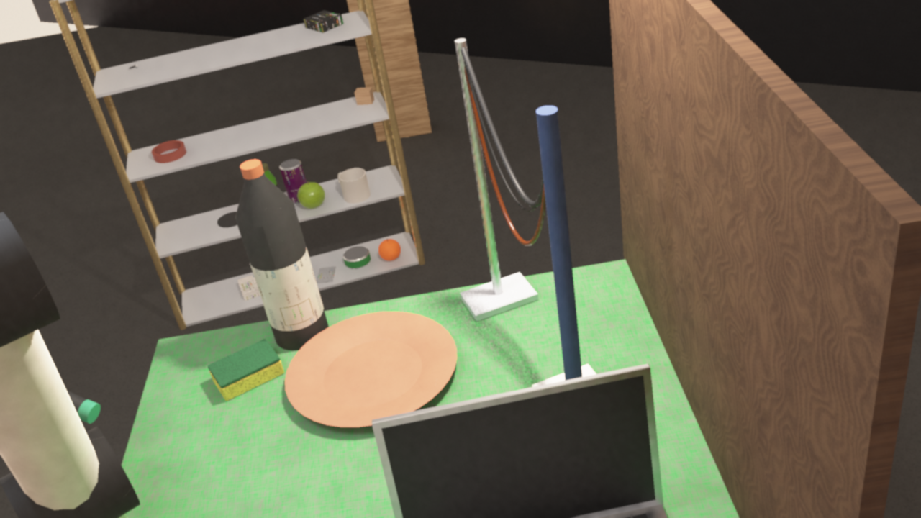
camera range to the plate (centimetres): 139
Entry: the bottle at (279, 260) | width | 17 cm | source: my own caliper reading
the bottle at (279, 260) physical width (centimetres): 17
